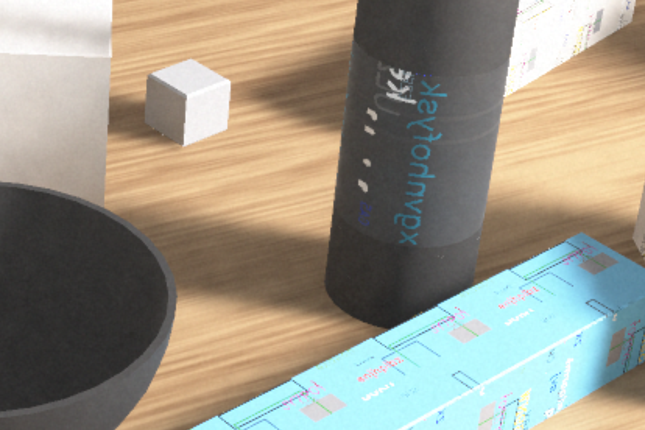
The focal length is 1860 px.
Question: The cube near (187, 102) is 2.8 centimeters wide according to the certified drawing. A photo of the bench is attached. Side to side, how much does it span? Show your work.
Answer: Real span = 2.8 cm (as stated)
No estimate is needed, so the answer is 2.8 cm.
